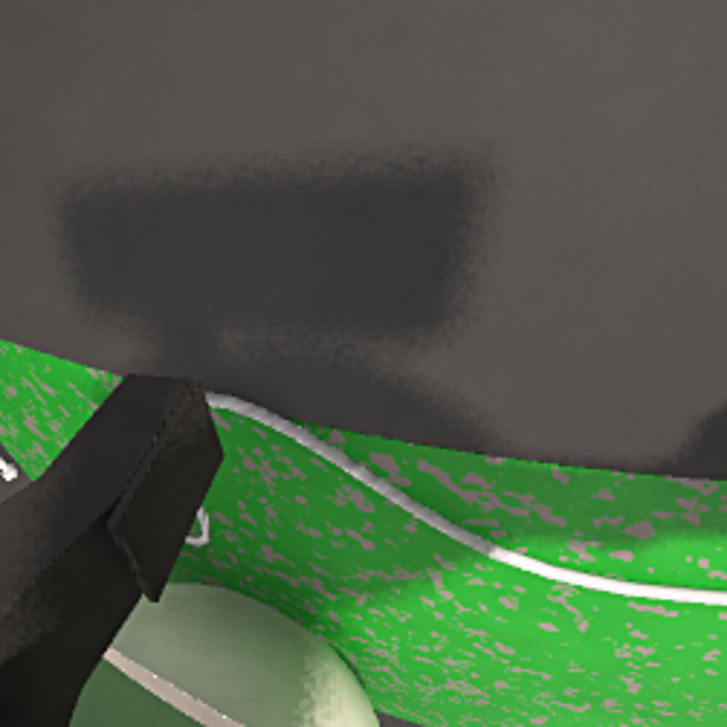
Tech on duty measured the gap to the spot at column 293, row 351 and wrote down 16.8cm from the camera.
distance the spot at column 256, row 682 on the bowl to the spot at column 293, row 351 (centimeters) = 19
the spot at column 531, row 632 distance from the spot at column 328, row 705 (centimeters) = 12
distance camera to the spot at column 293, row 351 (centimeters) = 16.8
